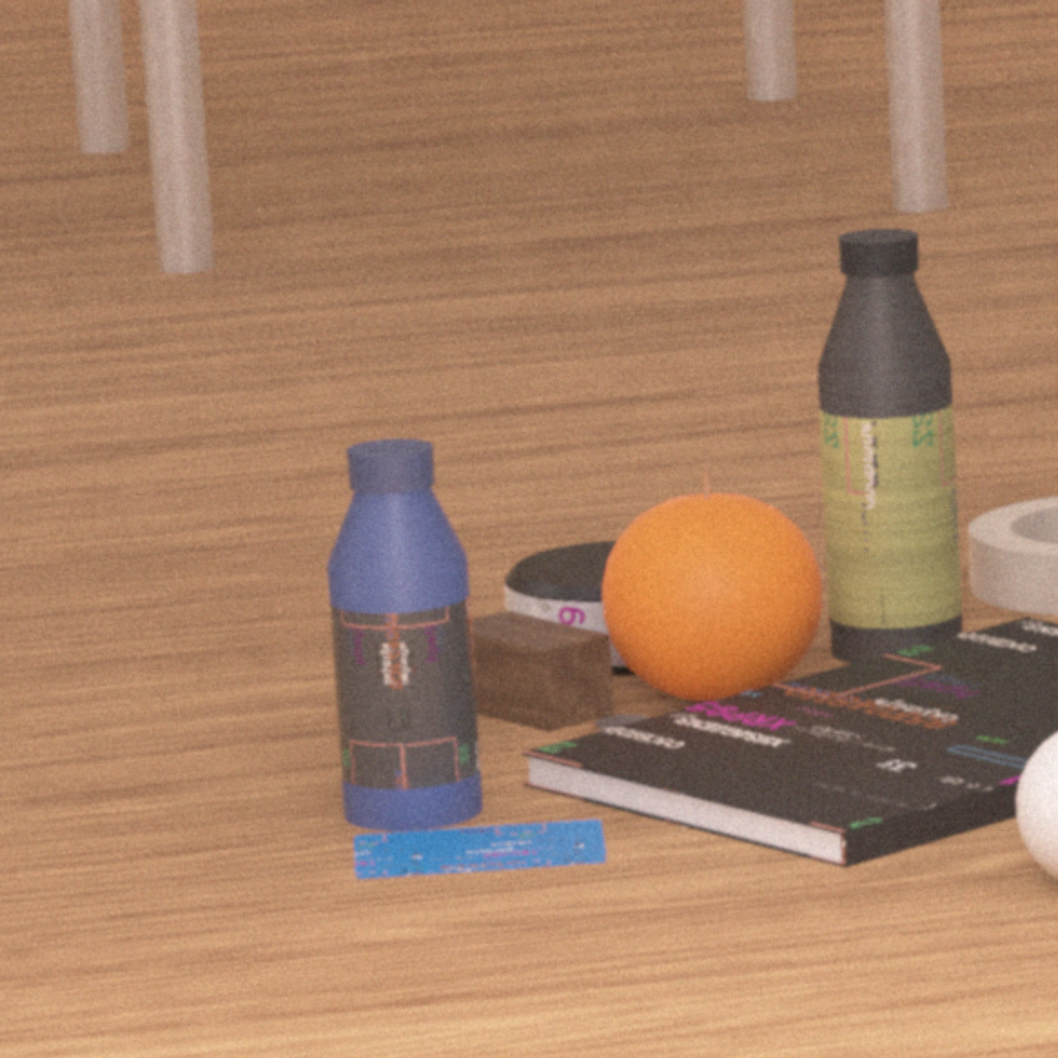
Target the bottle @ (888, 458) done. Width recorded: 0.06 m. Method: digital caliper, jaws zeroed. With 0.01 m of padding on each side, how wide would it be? It works out to 0.08 m.
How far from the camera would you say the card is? It's 2.8 m away.
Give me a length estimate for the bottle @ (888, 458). 0.19 m end to end.
